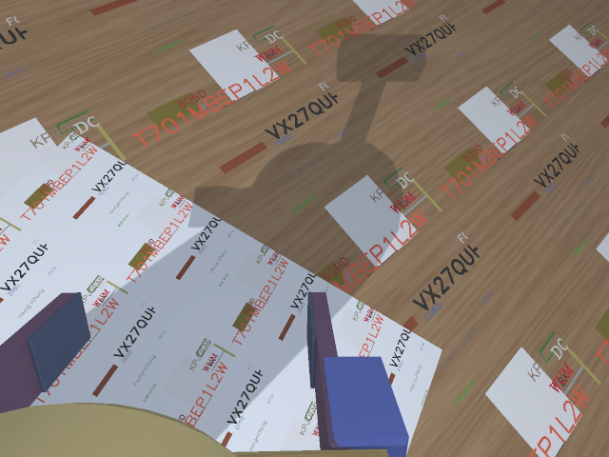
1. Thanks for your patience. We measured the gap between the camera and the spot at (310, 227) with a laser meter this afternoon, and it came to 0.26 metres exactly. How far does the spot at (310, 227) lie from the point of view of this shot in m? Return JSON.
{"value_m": 0.26}
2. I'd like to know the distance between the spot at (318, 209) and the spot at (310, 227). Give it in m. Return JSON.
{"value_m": 0.015}
